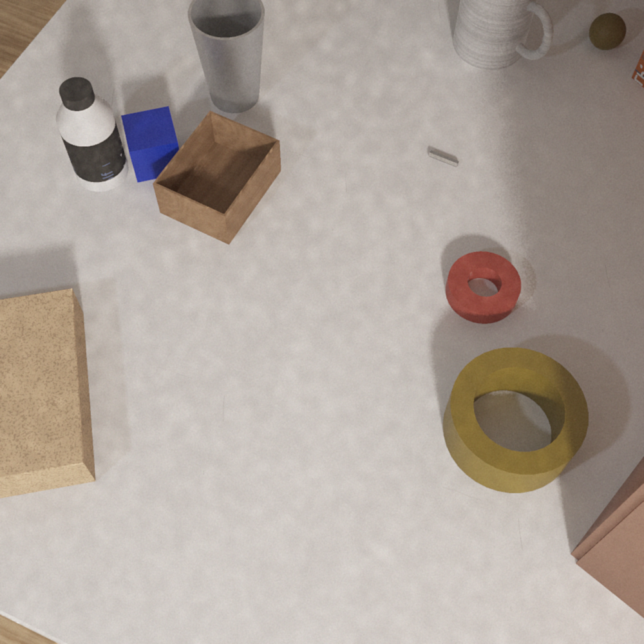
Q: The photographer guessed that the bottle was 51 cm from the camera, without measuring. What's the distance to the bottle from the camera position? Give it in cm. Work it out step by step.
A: Real size ≈ 5.3 cm
Edges: (63, 143), (116, 124)
Apparent size = √((116 − 63)² + (143 − 124)²) = 56 px
Focal length ≈ 880 px
Distance from the camera = focal length × real size / apparent size = 880 × 5.3 / 56 = 83.3 cm
